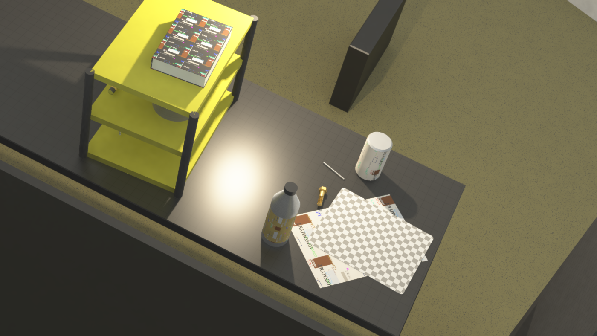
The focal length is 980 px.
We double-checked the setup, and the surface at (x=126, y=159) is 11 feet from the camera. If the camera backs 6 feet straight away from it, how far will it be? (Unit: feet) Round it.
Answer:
17
